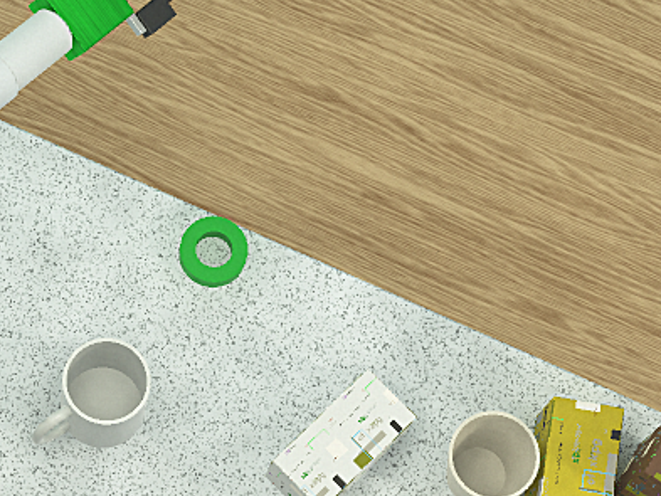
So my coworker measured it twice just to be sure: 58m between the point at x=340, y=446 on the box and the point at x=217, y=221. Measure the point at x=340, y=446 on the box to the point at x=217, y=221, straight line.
It looks closer to 0.24m, so I'd double-check that 58m.

